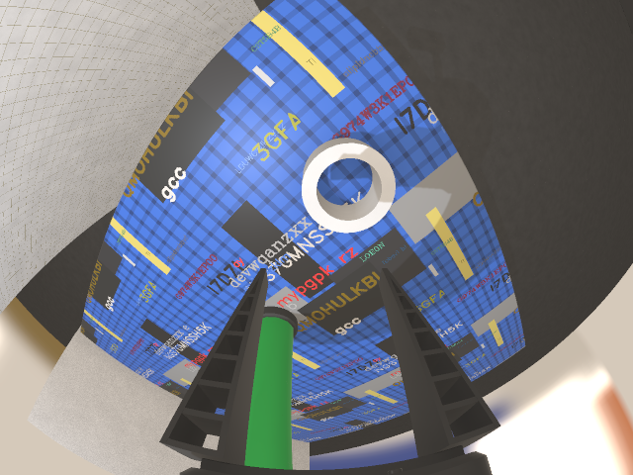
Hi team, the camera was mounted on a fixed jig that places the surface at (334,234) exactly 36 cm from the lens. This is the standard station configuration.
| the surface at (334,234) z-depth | 36 cm |
